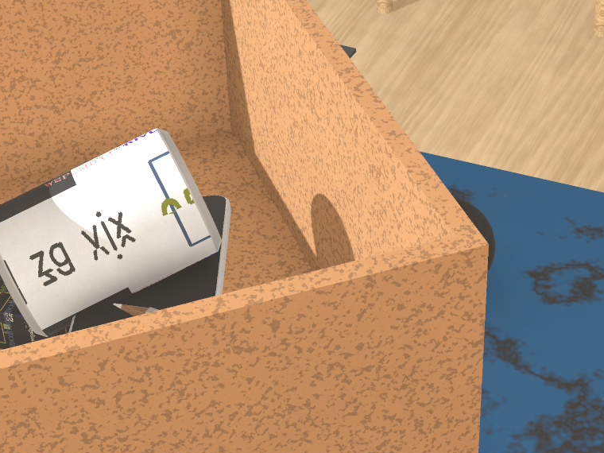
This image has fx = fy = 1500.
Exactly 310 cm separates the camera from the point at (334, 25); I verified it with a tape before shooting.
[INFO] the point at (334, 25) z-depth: 310 cm
